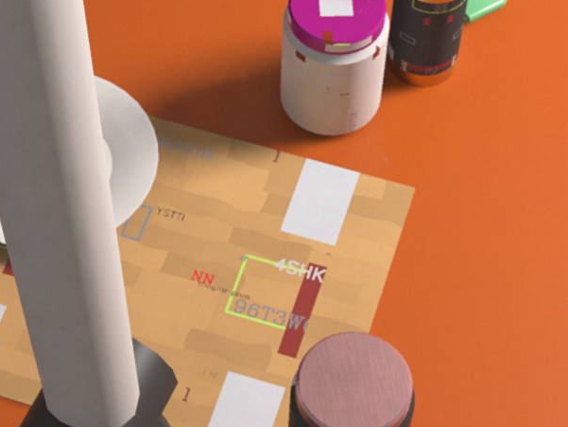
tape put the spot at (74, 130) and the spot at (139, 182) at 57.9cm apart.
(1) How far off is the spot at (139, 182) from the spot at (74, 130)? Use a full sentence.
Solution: Taking depth into account, the spot at (74, 130) and the spot at (139, 182) are 57.9cm apart.
